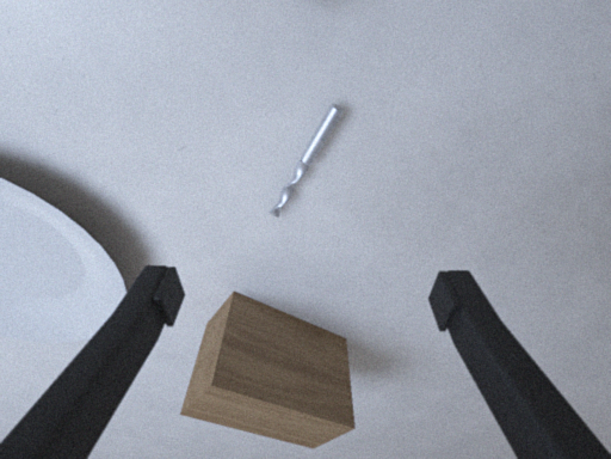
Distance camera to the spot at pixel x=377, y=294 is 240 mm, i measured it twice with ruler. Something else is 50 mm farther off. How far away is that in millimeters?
290 mm
